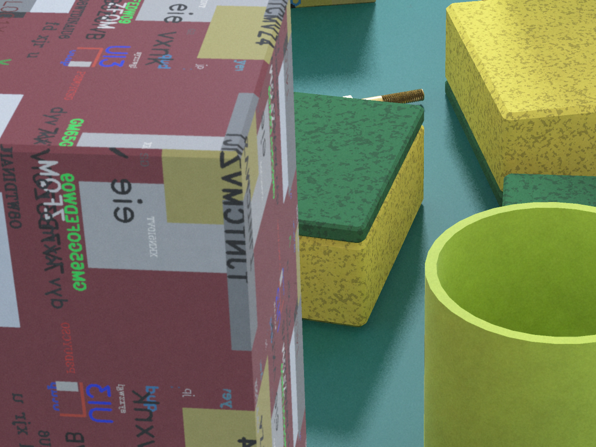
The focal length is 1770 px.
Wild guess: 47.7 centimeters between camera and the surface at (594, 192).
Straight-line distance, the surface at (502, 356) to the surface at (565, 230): 6.4 centimeters.
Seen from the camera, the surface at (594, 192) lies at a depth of 59.2 centimeters.
